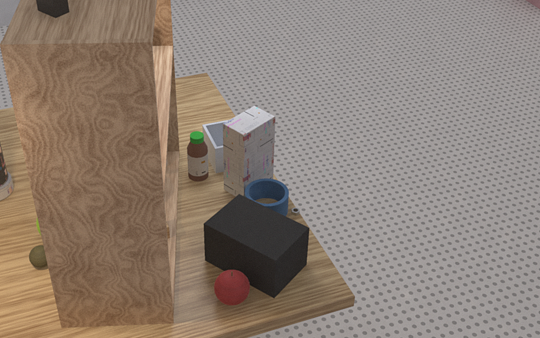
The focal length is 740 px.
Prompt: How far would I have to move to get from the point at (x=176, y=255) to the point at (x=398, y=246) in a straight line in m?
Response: 1.339 metres

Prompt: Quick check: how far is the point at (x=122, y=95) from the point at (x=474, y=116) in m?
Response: 2.551 metres

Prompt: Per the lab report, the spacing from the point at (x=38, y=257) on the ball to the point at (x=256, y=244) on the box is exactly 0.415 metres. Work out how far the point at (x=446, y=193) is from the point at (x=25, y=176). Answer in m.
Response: 1.744 metres

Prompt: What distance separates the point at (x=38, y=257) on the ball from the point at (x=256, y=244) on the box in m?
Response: 0.415 metres

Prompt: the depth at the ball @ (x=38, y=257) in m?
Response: 1.378 metres

